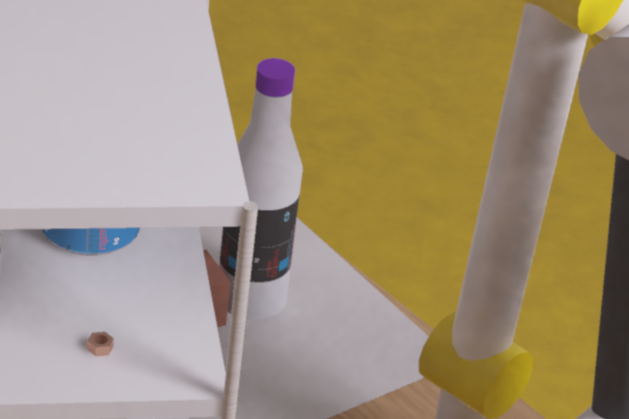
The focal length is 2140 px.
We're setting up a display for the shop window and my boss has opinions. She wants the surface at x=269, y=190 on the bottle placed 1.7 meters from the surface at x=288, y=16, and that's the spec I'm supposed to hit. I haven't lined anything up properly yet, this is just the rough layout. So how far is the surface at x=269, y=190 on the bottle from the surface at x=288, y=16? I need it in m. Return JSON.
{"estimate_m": 1.9}

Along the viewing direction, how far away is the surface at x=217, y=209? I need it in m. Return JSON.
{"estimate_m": 1.34}

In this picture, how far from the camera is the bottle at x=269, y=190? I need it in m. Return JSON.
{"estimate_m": 1.71}

